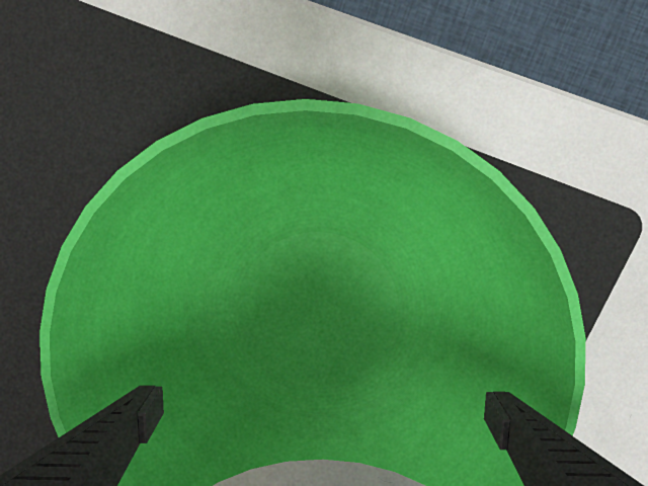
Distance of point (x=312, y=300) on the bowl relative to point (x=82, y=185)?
Close to 4.2 inches.
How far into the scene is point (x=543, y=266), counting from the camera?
I'd estimate 6.6 inches.
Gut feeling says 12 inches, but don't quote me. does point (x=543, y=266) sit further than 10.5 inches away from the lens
no
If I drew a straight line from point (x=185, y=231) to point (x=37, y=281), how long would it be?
Roughly 3.1 inches.
